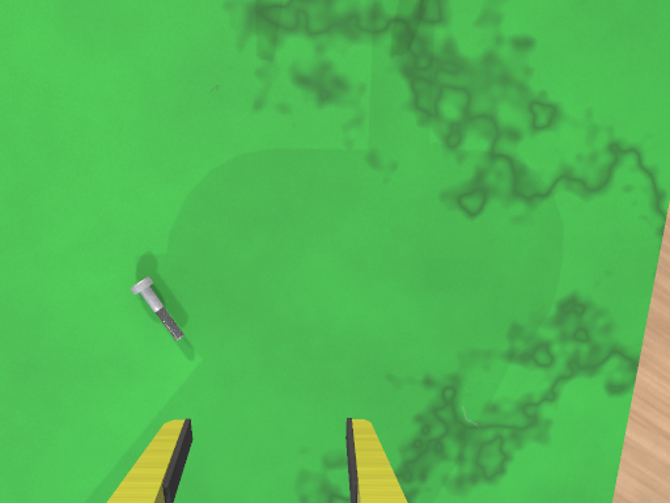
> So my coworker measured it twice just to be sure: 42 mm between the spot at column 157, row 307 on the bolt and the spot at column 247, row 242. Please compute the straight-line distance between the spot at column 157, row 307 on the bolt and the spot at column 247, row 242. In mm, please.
42 mm
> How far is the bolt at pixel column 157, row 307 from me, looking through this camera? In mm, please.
approximately 188 mm
